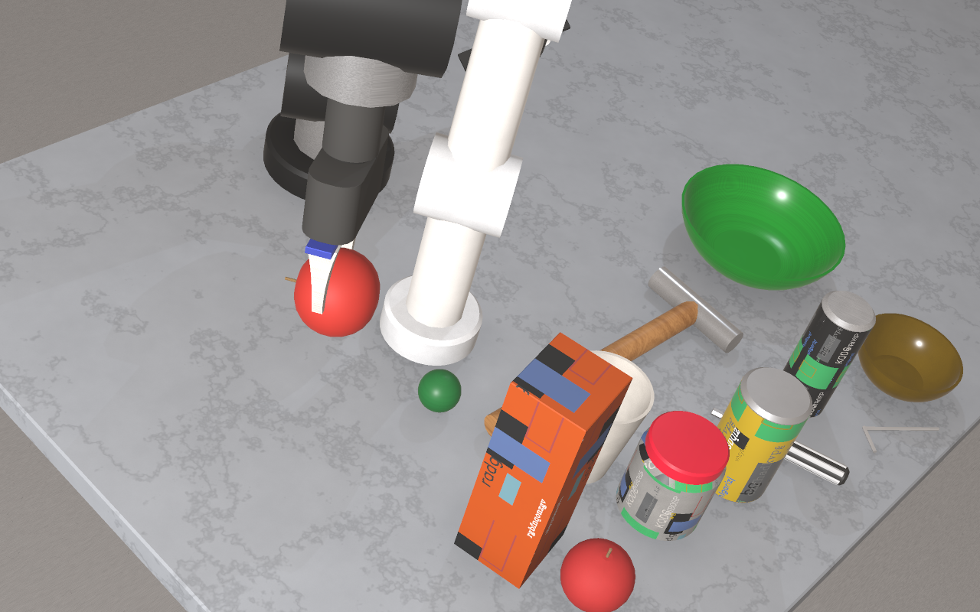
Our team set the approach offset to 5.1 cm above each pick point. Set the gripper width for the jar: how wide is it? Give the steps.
Distance from the camera ≈ 117.3 cm
Opposite edges: (632, 455), (712, 495)
Size in pixels = √((712 − 632)² + (495 − 455)²) = 89 px
Focal length ≈ 1370 px
Physical size = distance from the camera × size in pixels / focal length = 117.3 × 89 / 1370 = 7.6 cm
